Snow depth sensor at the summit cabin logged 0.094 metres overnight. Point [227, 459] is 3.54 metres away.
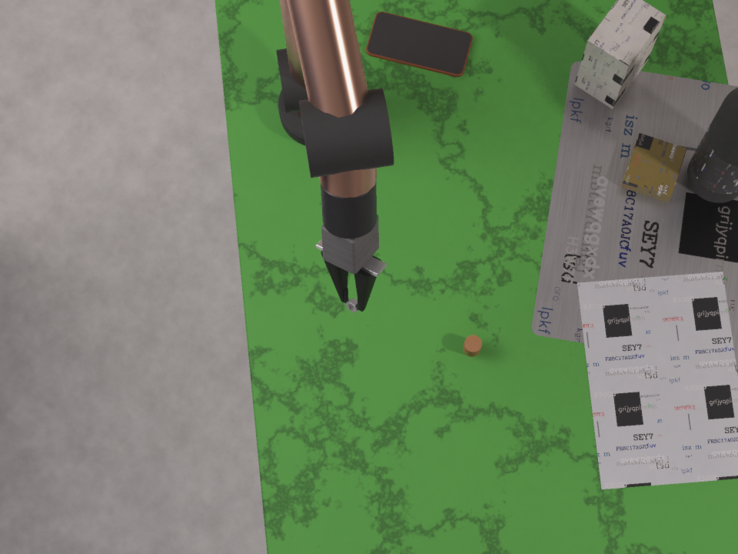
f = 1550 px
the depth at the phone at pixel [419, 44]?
2.73 metres.
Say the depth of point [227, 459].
3.54 metres.
